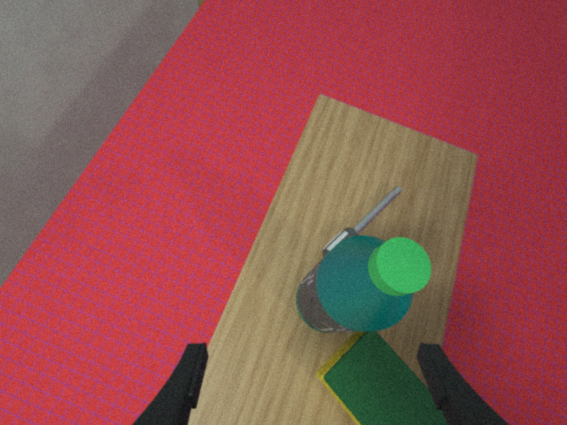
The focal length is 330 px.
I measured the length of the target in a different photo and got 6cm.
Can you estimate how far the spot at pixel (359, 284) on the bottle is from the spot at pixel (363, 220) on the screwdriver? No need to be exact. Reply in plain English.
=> roughly 18cm
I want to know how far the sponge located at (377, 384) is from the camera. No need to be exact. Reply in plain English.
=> Depth: 29cm.
